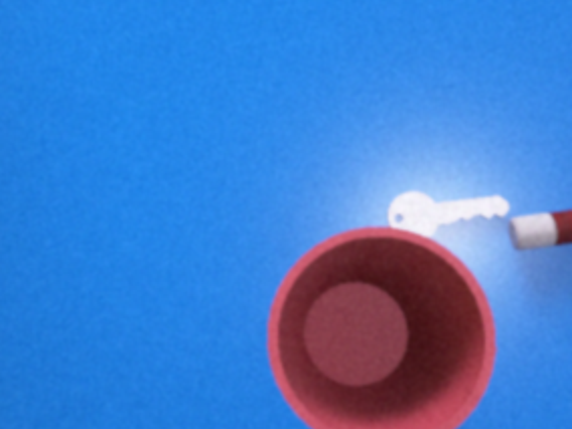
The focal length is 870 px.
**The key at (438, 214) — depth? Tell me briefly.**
Roughly 35.5 cm.

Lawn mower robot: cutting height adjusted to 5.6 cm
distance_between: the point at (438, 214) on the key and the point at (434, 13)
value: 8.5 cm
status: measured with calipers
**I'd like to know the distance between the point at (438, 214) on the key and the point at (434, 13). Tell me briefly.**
The stated value is 8.5 cm.

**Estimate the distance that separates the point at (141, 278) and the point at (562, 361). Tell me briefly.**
It comes to 17.1 cm.

